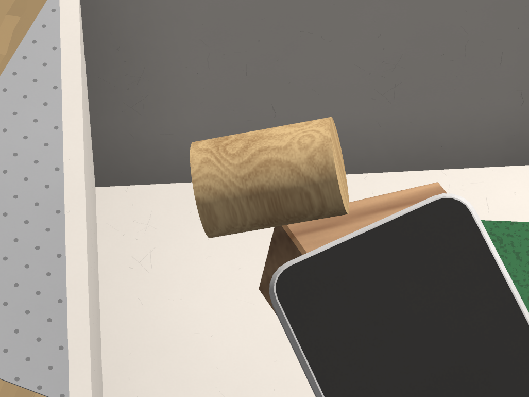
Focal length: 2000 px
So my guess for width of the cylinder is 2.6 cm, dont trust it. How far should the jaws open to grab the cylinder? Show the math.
Depth ≈ 62.7 cm
Opposite edges: (260, 129), (277, 225)
Size in the image = sqrt((277 - 260)^2 + (225 - 129)^2) = 97 px
Real size = depth * size in the image / focal length = 62.7 * 97 / 2000 = 3.0 cm
